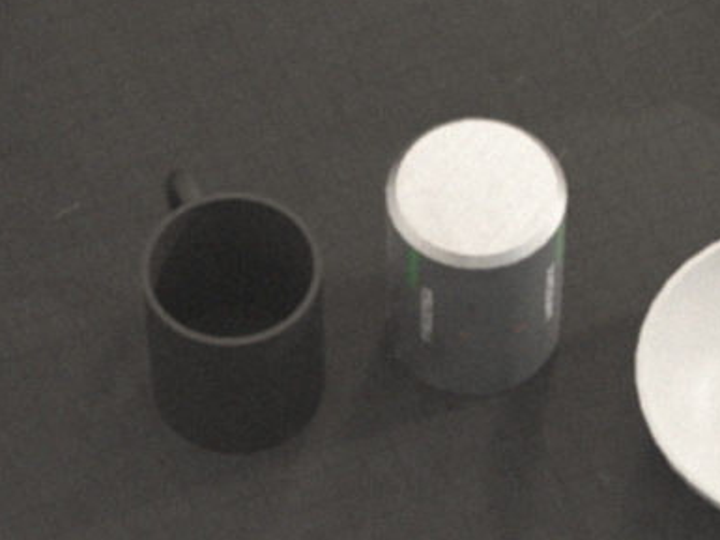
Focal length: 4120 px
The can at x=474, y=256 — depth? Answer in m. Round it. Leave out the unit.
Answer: 1.7
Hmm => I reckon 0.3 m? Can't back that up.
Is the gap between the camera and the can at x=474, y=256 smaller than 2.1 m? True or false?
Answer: True
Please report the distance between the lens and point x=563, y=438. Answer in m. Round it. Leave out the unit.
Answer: 1.8
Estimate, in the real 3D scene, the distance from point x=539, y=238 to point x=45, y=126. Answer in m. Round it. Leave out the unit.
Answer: 0.3
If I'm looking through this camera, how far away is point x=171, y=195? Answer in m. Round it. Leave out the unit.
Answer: 1.8
